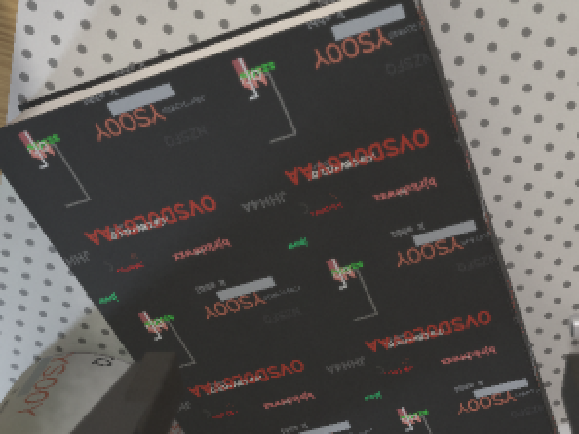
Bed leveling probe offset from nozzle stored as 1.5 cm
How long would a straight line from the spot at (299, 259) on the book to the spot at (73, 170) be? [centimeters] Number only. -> 7.5
